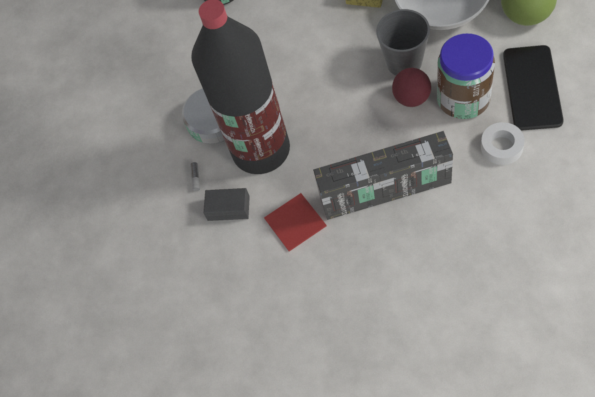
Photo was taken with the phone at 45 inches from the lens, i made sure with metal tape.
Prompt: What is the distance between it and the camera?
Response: 45 inches

